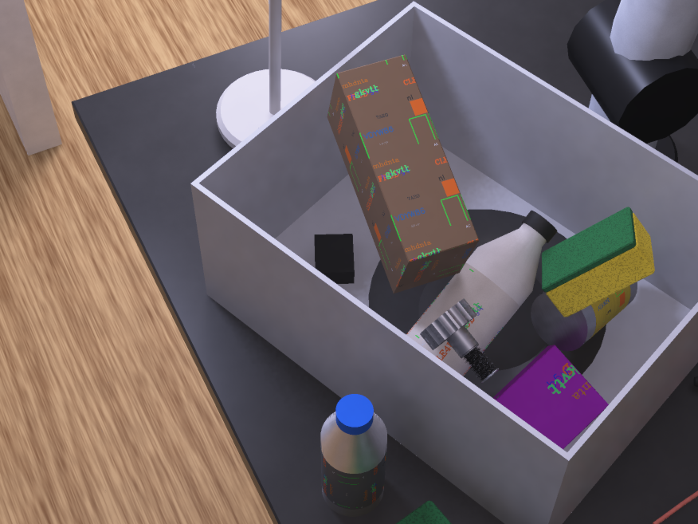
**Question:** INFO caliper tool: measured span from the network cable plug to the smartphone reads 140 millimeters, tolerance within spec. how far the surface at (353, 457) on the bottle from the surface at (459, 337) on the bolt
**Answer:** 135 millimeters

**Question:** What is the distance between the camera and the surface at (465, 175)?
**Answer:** 1343 millimeters

